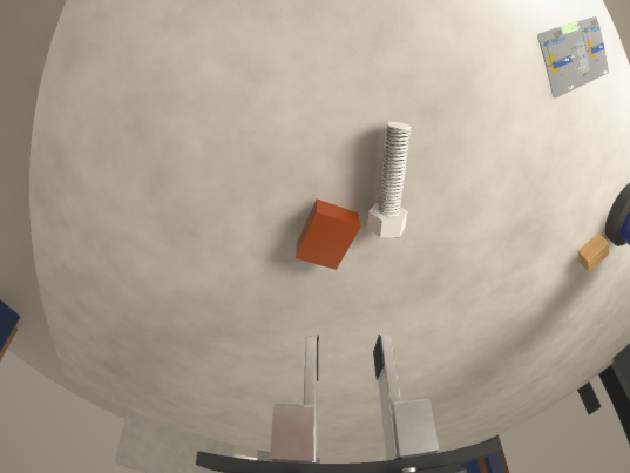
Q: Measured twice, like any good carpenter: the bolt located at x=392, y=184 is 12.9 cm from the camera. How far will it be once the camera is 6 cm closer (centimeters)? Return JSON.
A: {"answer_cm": 6.9}
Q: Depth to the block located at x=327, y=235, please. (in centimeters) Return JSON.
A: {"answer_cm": 14.6}
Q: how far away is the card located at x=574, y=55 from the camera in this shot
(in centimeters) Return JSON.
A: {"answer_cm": 8.8}
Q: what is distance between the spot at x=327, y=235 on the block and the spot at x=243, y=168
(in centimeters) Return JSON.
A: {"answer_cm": 5.5}
